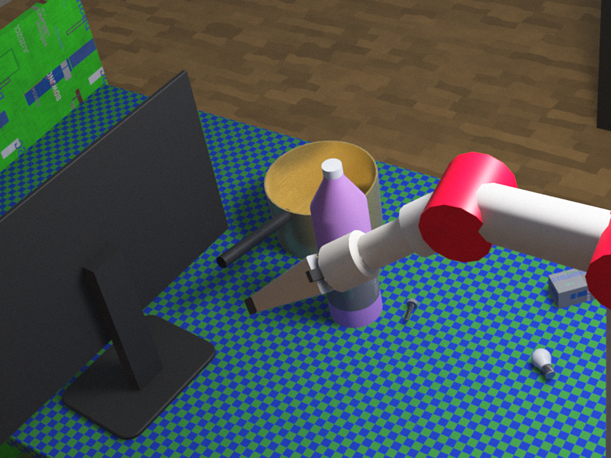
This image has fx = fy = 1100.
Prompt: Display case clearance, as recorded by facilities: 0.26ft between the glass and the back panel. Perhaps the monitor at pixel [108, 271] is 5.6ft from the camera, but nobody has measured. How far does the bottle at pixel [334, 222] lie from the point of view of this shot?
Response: ~5.4ft

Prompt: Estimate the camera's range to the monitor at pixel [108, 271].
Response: ~5.2ft

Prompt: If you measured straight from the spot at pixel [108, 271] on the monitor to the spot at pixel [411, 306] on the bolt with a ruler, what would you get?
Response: ~1.7ft

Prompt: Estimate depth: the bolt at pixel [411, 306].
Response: ~5.9ft

